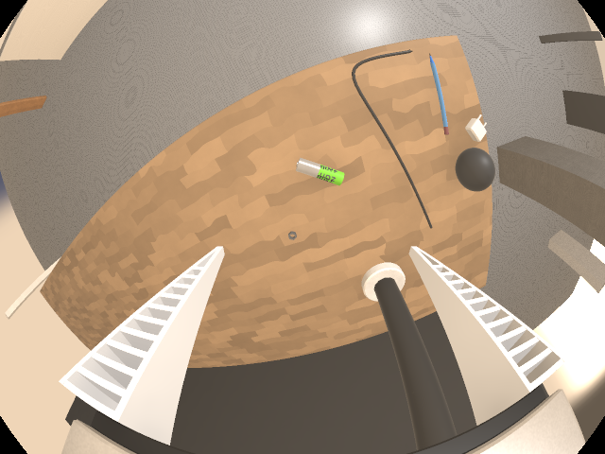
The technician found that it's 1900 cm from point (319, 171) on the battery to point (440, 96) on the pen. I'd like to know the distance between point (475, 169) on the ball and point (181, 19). Somewhere around 158 cm.
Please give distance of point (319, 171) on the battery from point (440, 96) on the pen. 1900 cm can't be right. It looks like about 24 cm.
